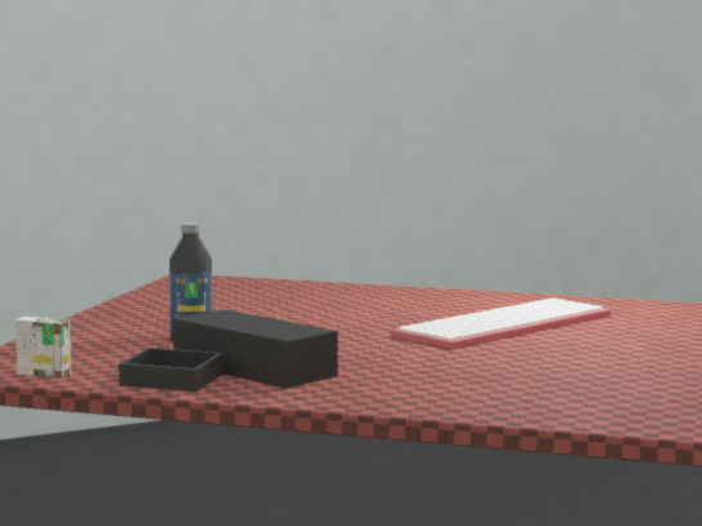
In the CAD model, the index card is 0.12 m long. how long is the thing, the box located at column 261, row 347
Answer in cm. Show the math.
Depth ≈ 217.1 cm
Edges: (173, 333), (336, 364)
Span in pixels = √((336 - 173)² + (364 - 333)²) = 166 px
Focal length ≈ 1480 px
Actual span = depth × span in pixels / focal length = 217.1 × 166 / 1480 = 24.4 cm
